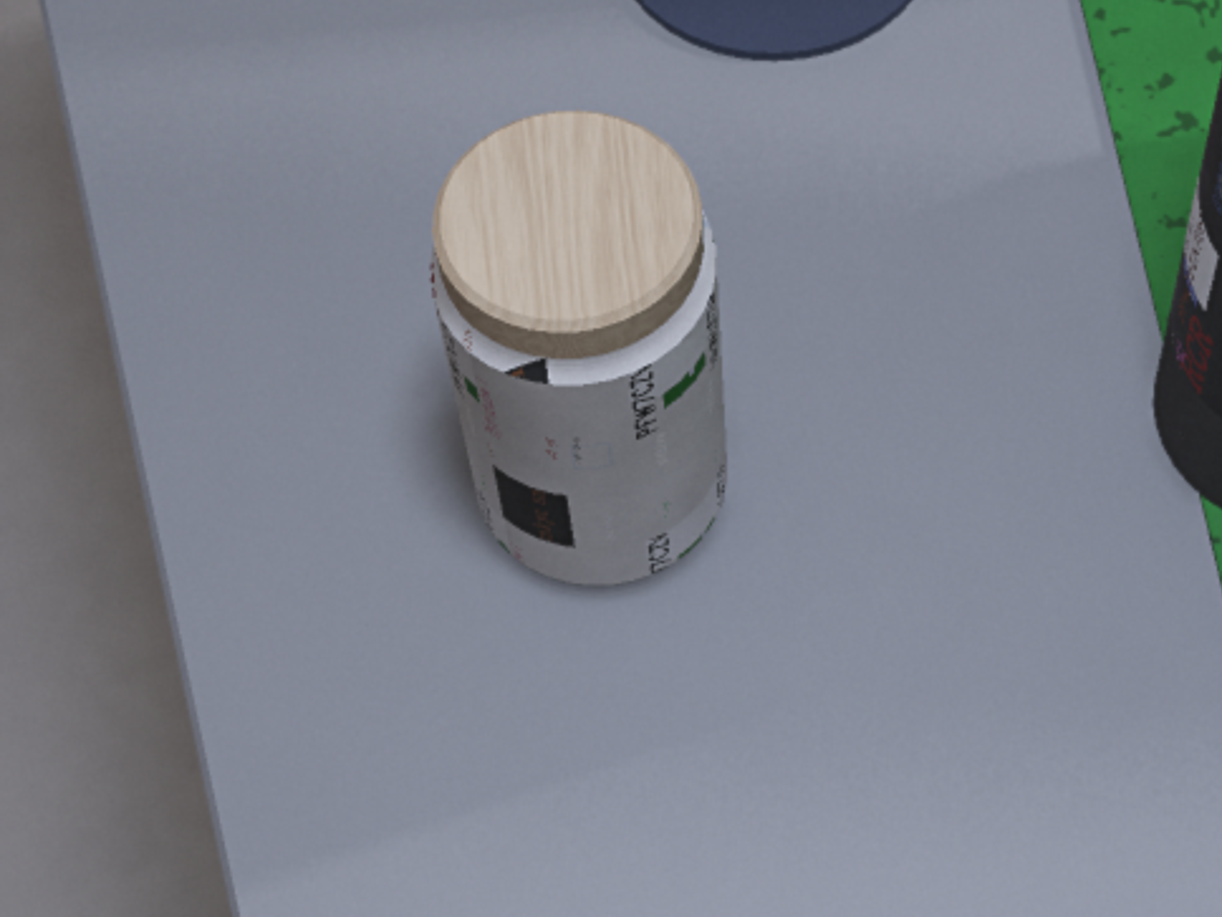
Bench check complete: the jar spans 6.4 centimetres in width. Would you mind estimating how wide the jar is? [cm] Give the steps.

Real size = 6.4 cm (from the question)
No estimate is needed, so the answer is 6.4 cm.
